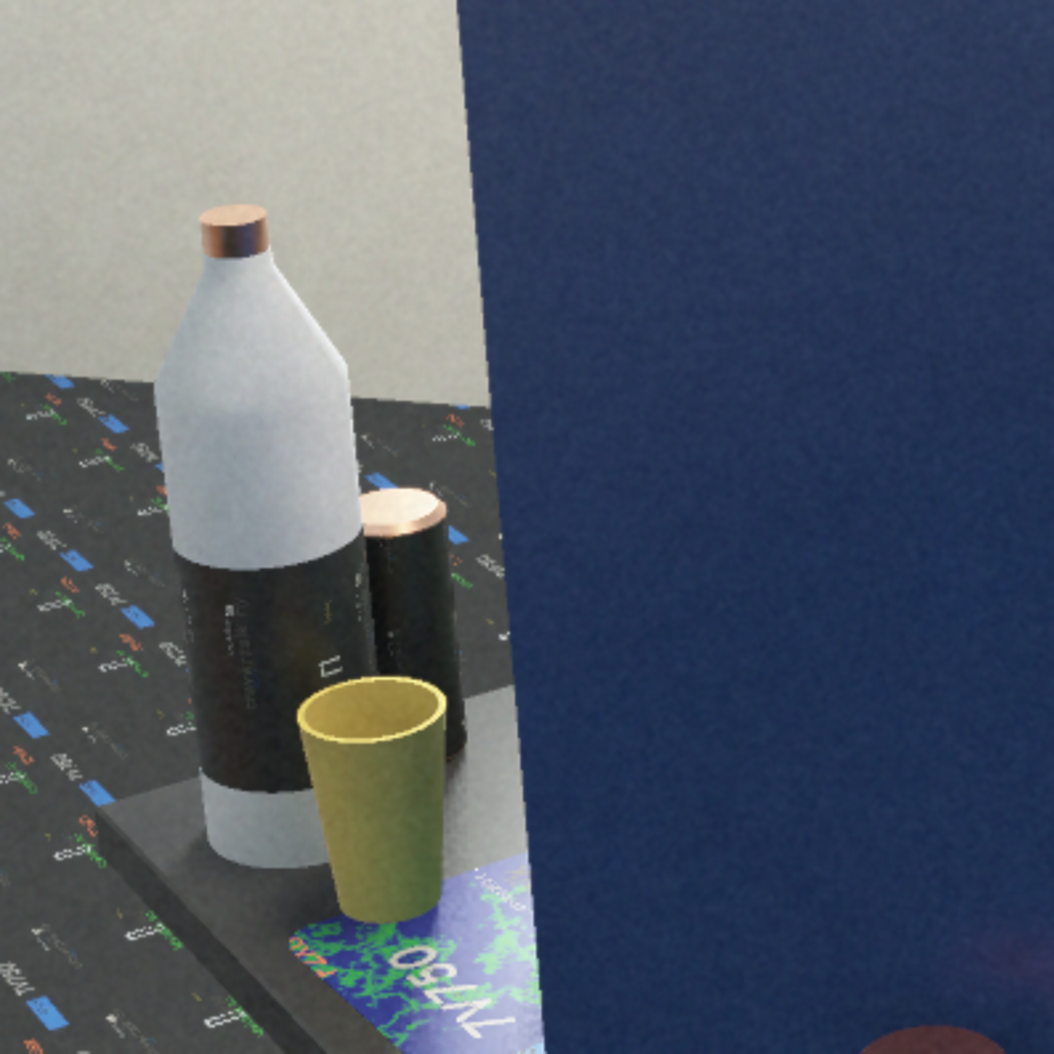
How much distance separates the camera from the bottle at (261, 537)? It's about 5.6ft away.
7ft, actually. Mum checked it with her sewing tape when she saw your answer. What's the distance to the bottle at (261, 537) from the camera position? The depth is 7ft.
